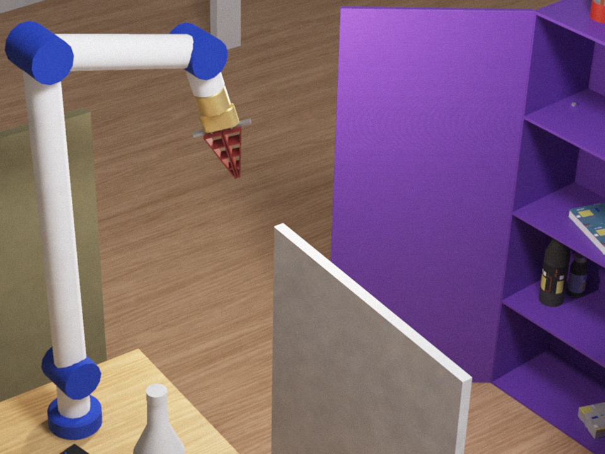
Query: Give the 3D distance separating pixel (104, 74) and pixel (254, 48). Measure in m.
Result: 0.56m
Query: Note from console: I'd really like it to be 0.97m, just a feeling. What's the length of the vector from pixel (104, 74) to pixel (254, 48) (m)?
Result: 0.56m
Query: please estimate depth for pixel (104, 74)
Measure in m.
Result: 5.03m
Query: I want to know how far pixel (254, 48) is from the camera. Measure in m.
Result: 5.23m
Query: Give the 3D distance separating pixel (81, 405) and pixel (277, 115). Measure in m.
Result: 2.51m
